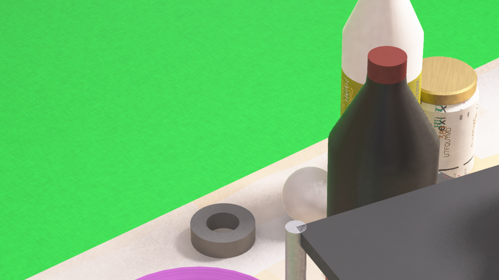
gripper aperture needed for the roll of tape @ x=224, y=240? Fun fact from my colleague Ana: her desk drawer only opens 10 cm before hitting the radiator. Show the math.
Distance ≈ 148.7 cm
Edge pixels: (190, 231), (255, 230)
Size in pixels = sqrt((255 - 190)^2 + (231 - 230)^2) = 65 px
Focal length ≈ 1560 px
True size = distance * size in pixels / focal length = 148.7 * 65 / 1560 = 6.2 cm
